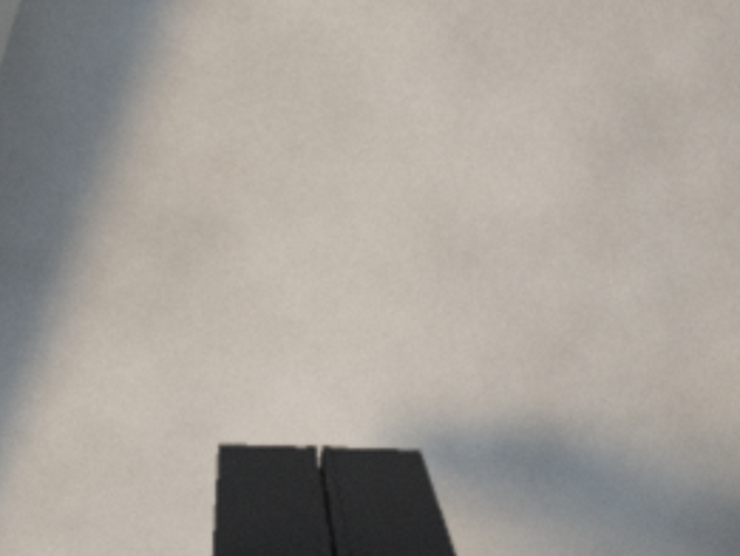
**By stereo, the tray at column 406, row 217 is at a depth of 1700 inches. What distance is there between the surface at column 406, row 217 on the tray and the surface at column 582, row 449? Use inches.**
Straight line: 2.2 inches.

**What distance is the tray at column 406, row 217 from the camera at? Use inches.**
1700 inches can't be right. It looks like about 6.8 inches.

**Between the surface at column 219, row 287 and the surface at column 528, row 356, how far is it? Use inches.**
That's roughly 2.2 inches.

